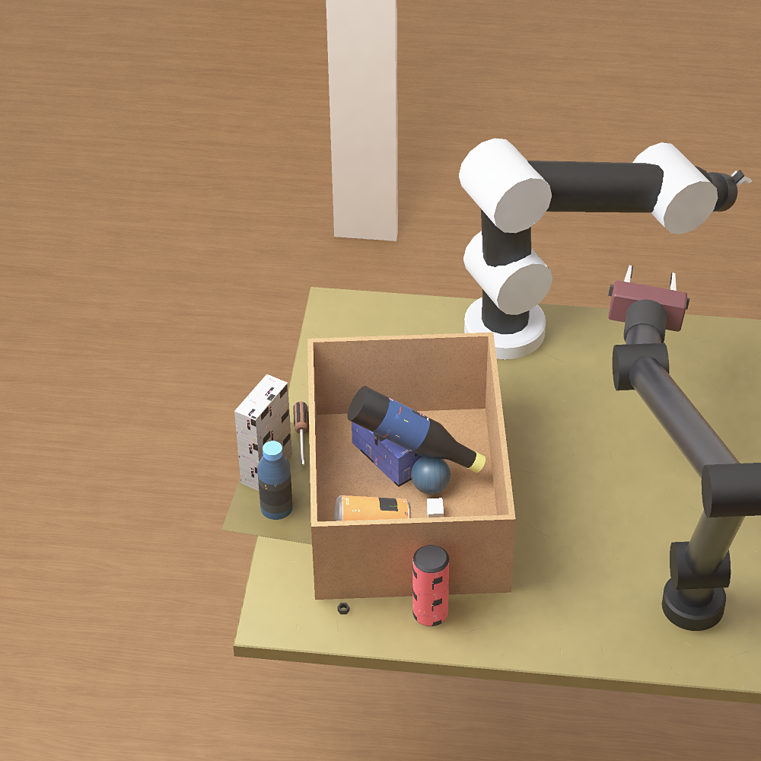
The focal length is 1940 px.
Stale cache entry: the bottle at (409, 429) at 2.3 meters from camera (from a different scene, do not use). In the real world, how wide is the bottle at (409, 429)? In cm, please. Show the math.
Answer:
Distance from the camera: about 302.7 cm
Endpoints: (409, 450), (426, 416)
Size in the image = sqrt((426 - 409)^2 + (450 - 416)^2) = 38 px
Actual size = distance from the camera * size in the image / focal length = 302.7 * 38 / 1940 = 5.9 cm
